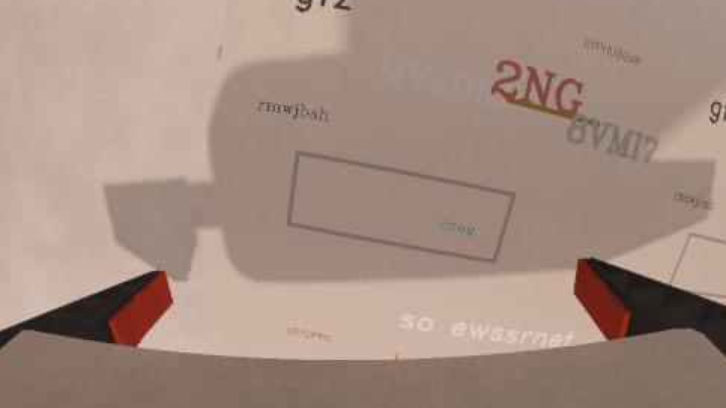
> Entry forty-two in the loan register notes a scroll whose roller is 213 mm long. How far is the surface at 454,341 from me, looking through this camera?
114 mm.
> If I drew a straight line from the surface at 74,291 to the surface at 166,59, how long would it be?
87 mm.
